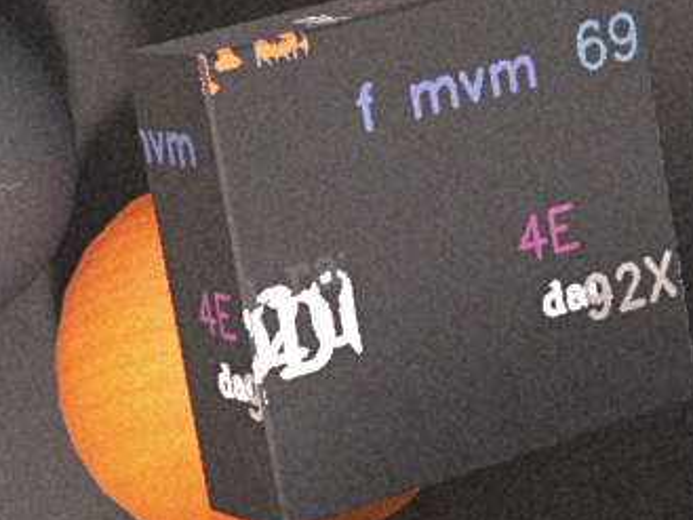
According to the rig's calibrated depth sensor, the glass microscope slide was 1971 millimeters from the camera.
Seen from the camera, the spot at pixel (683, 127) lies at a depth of 630 millimeters.
